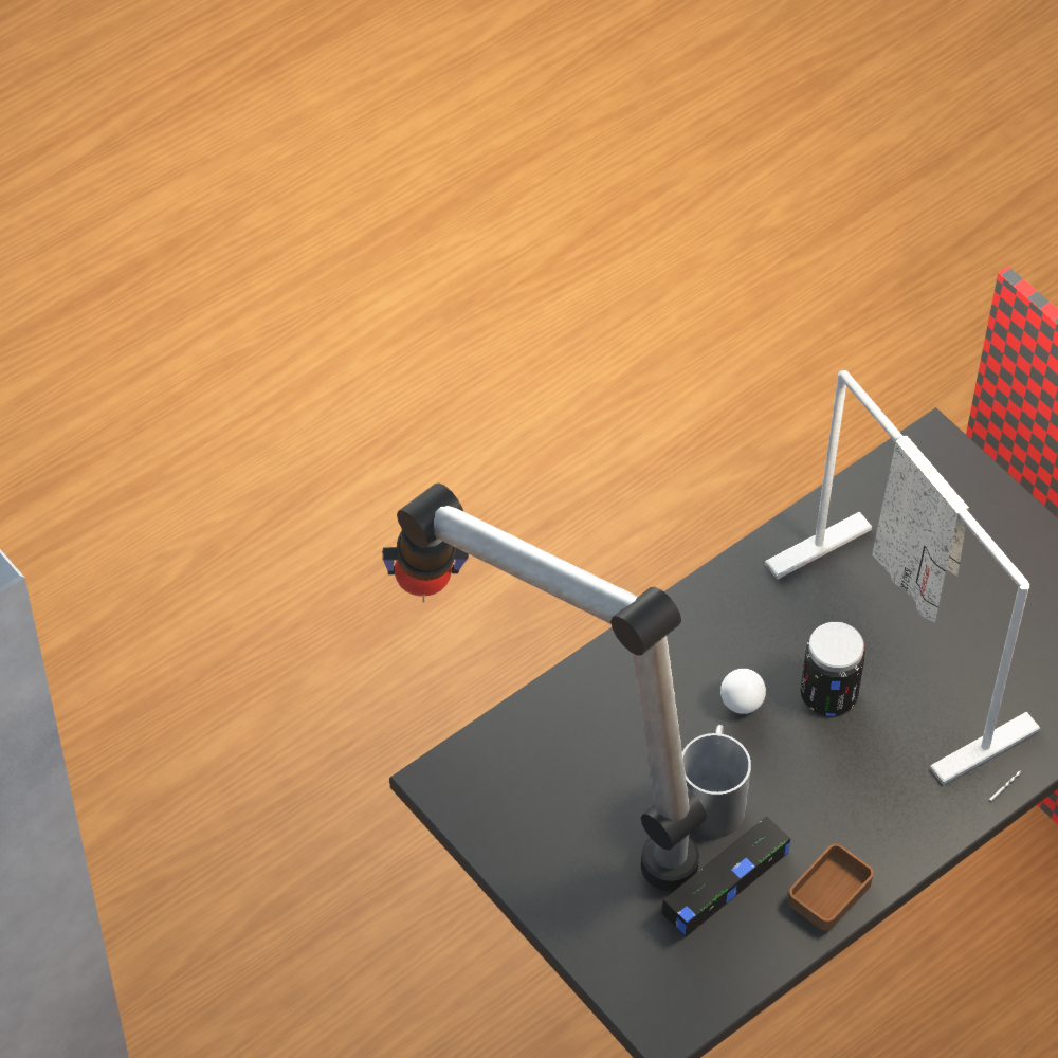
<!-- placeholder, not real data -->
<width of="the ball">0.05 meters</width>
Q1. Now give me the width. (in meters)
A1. 0.06 meters

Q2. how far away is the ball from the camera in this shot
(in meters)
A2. 4.23 meters

